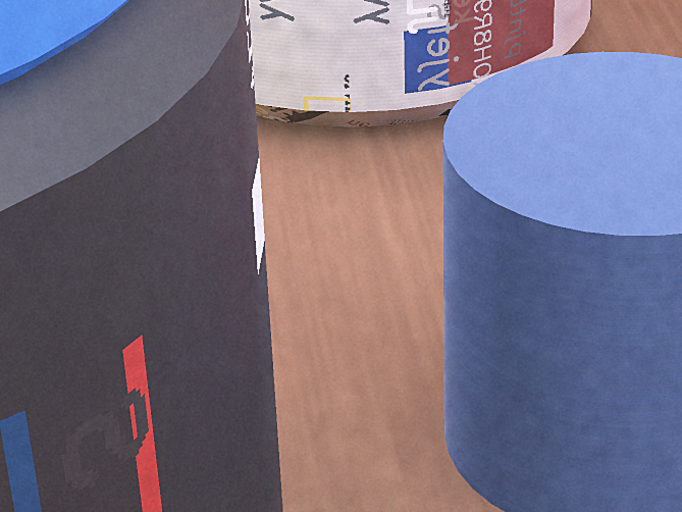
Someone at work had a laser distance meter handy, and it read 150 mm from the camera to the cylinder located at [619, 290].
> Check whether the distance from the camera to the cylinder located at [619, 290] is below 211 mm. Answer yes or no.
Yes
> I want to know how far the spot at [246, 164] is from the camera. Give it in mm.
115 mm from the camera.
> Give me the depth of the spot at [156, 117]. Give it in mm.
The camera is 101 mm from the spot at [156, 117].
